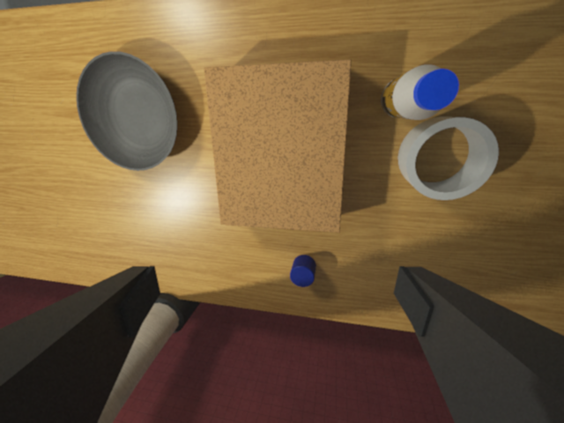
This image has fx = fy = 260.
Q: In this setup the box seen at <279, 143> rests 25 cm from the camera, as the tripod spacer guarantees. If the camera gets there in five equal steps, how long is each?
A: 5 cm
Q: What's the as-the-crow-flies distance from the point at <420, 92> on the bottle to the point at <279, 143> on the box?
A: ~12.3 cm
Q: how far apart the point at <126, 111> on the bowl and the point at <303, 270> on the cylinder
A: ~28.9 cm
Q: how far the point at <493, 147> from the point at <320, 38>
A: ~18.7 cm
